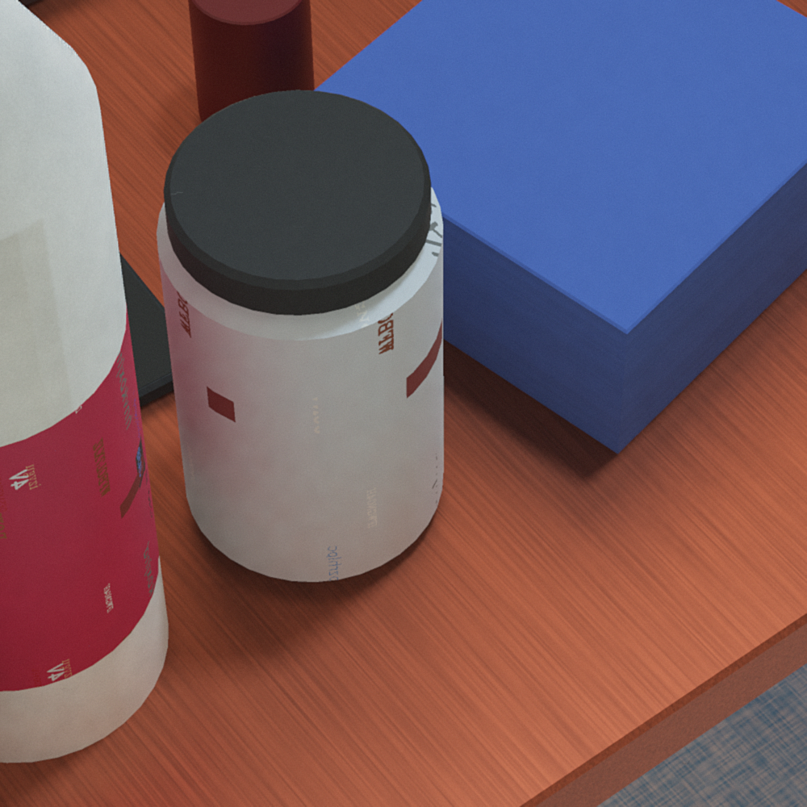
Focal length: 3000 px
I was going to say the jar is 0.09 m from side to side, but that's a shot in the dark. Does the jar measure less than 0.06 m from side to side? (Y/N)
N.
